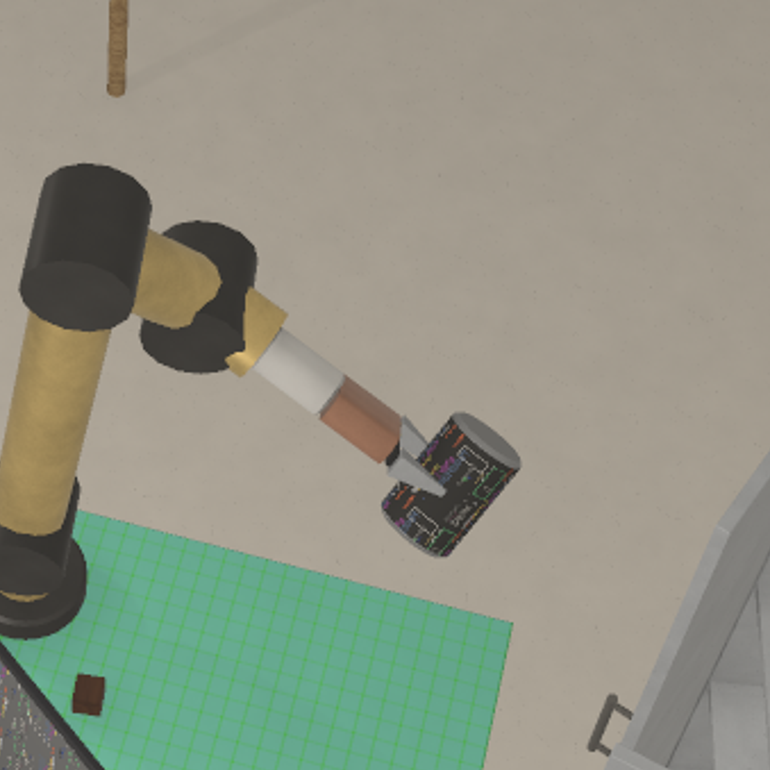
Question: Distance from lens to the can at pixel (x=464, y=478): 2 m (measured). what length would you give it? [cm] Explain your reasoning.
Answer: Depth = 200.0 cm (as stated)
Opposite edges: (406, 539), (493, 432)
Size in pixels = sqrt((493 - 406)**2 + (539 - 432)**2) = 138 px
Focal length ~ 2320 px
Real size = depth * size in pixels / focal length = 200.0 * 138 / 2320 = 11.9 cm
